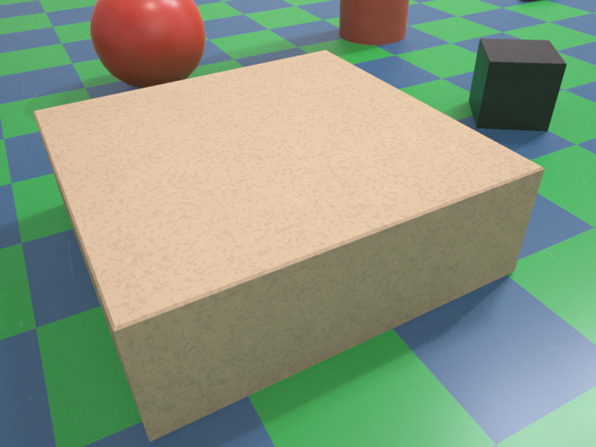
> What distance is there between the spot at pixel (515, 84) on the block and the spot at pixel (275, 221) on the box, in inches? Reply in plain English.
Roughly 8 in in a straight line.
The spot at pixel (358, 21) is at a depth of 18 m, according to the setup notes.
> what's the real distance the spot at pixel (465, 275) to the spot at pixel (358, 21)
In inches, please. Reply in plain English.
12 in or so.
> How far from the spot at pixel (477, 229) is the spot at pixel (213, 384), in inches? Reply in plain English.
The distance is about 4 in.
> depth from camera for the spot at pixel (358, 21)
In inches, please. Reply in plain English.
It looks closer to 18 in, so I'd double-check that 18 m.
